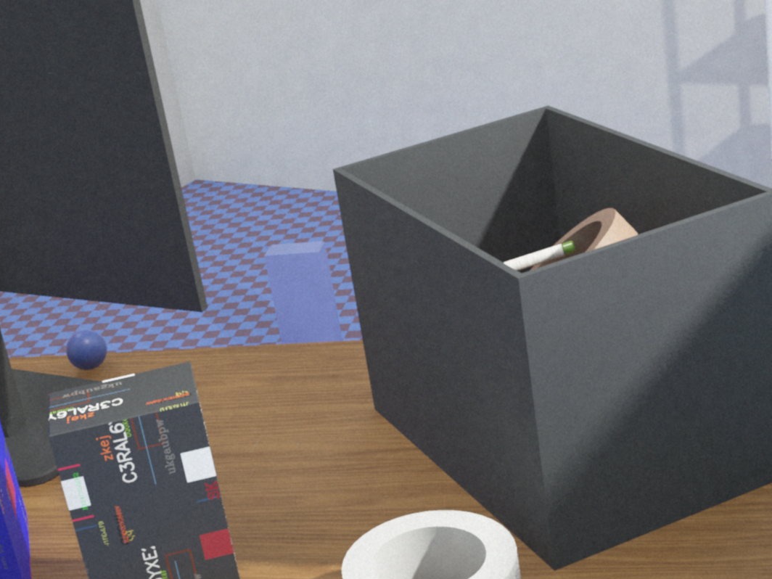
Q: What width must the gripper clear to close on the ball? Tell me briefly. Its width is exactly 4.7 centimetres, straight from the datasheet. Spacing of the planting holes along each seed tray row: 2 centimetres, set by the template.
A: Edge to edge, the ball spans 4.7 centimetres.
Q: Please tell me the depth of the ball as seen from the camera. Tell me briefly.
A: Relative to the camera, the ball sits at a depth of 171.3 centimetres.
